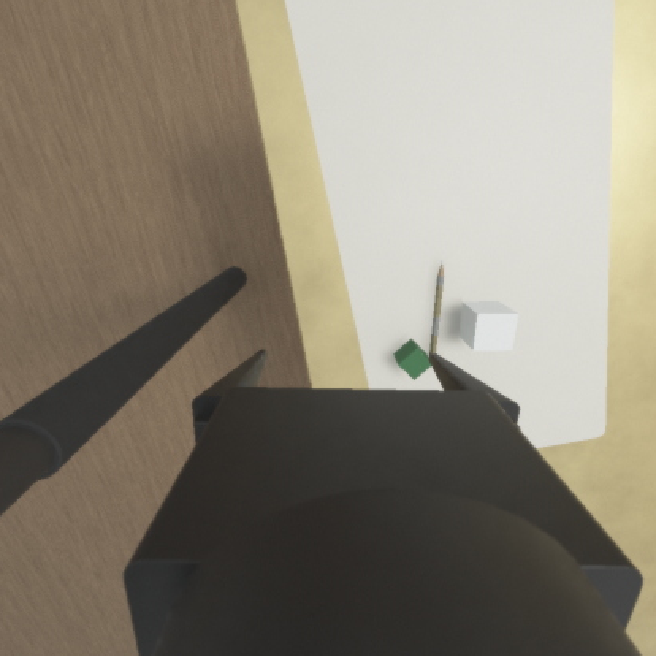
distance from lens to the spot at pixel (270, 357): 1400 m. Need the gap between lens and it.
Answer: It looks closer to 1384 mm, so I'd double-check that 1400 m.
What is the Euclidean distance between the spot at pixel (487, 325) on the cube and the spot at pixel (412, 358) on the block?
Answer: 82 mm
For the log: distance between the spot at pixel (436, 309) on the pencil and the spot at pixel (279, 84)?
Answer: 270 mm
